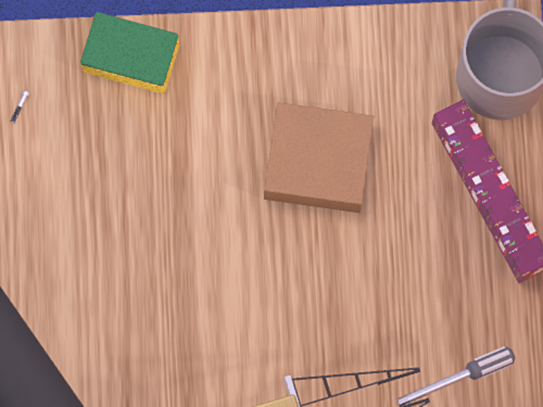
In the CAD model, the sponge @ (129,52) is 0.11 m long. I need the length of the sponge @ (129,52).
0.11 m.

